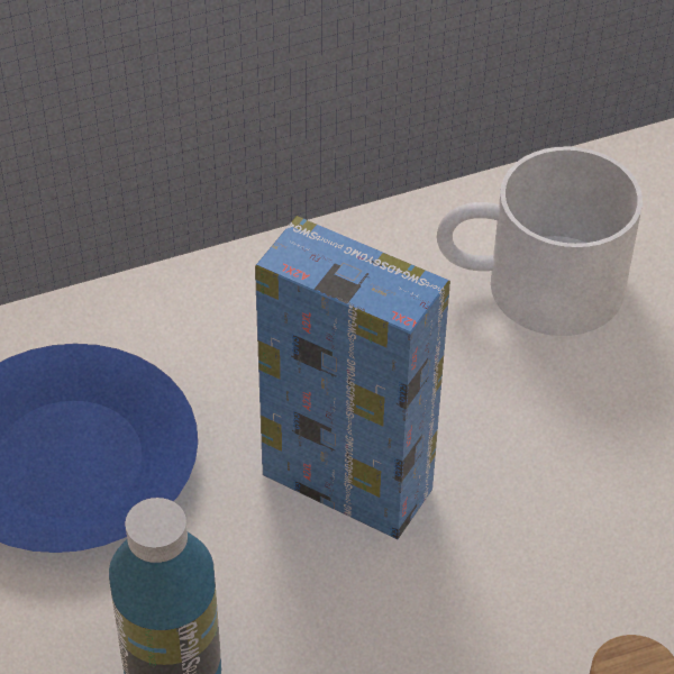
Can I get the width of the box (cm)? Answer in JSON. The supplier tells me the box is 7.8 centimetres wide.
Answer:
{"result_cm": 7.8}
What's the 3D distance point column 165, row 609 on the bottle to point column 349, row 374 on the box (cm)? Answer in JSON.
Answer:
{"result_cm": 12.6}
